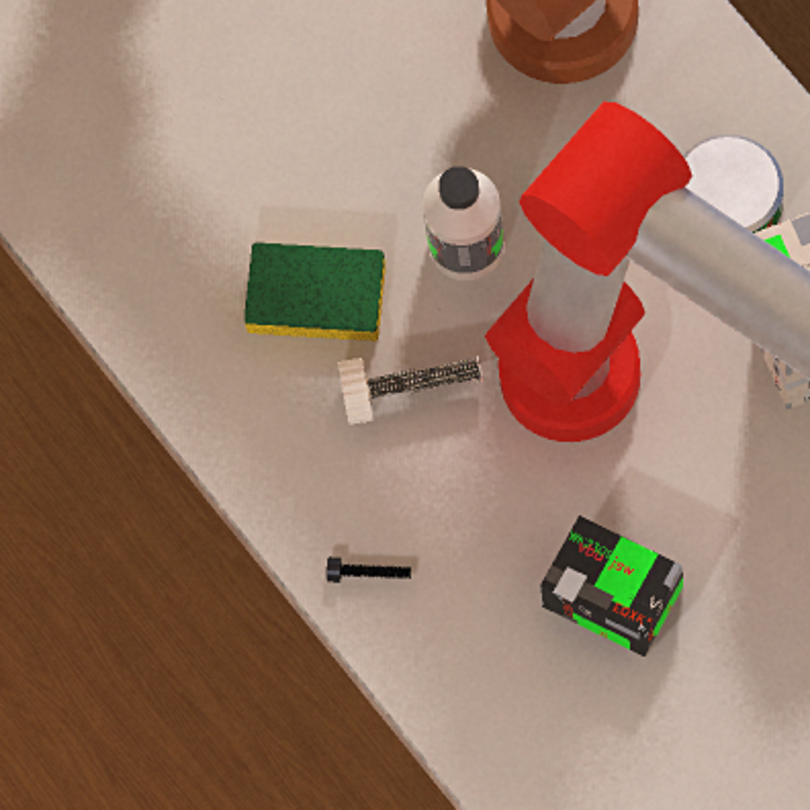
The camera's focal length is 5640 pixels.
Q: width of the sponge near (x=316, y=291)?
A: Somewhere near 0.07m.
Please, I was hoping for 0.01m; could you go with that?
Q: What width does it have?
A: Around 0.07m across.
